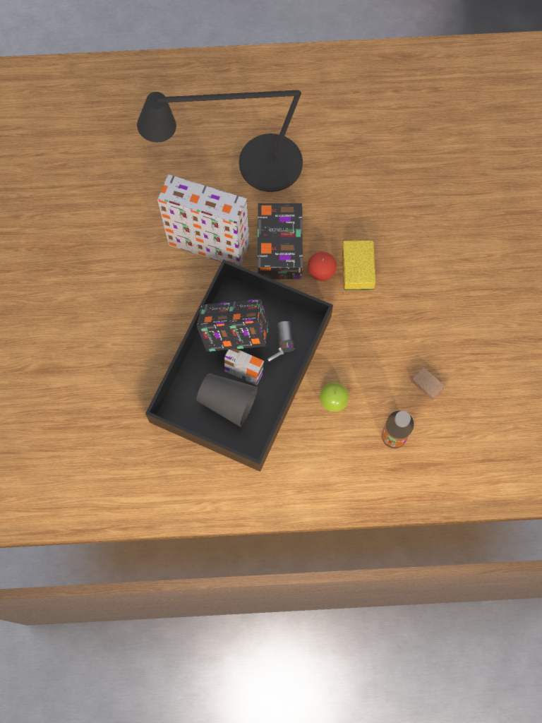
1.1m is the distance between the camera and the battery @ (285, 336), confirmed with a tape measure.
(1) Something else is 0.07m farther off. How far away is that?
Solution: 1.17m
